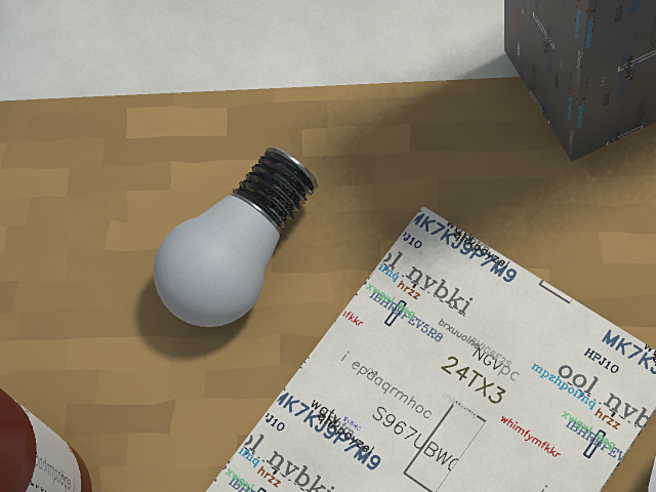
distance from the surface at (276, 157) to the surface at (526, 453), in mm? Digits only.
148
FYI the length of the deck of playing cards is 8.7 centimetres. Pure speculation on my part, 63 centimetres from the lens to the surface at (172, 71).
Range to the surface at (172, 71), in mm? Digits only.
583
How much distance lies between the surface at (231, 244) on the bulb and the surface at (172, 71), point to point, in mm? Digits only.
114
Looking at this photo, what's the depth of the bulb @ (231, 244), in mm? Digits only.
503
